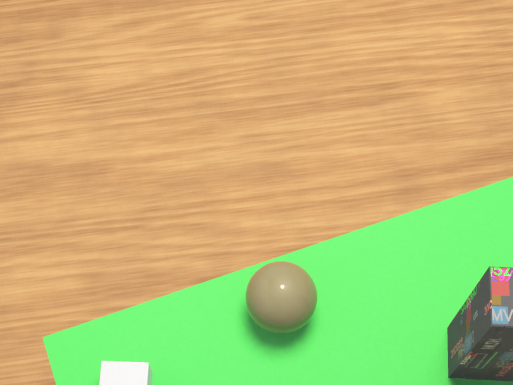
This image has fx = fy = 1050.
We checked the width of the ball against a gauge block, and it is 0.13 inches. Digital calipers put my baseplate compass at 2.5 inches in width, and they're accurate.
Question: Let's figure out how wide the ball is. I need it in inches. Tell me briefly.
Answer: That 0.13 inches doesn't fit this picture. I'd estimate 2.2 inches.

